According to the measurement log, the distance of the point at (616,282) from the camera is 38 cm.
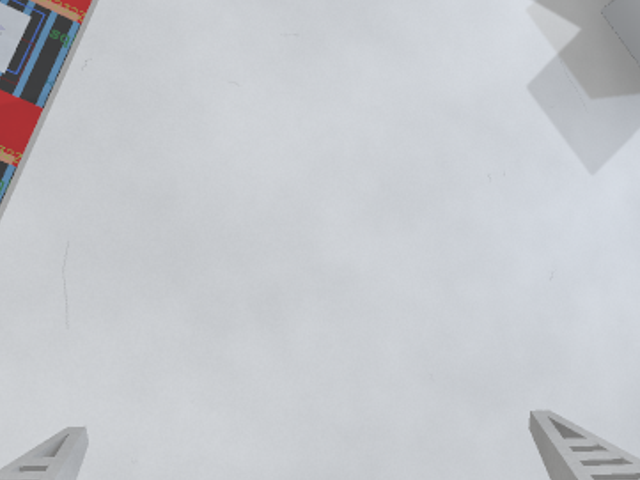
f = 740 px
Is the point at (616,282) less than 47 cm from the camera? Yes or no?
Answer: yes
